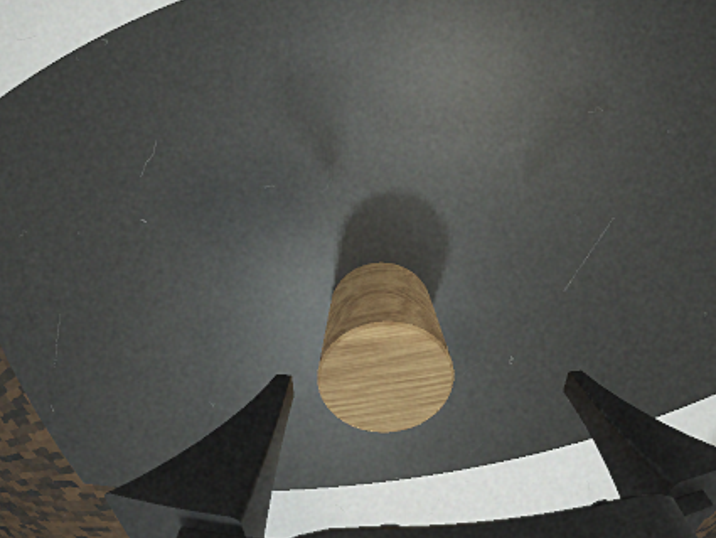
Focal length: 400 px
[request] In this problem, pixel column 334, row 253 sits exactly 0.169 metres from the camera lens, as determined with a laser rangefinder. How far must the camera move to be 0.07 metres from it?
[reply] 0.099 metres.
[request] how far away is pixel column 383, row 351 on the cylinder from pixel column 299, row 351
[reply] 0.075 metres.
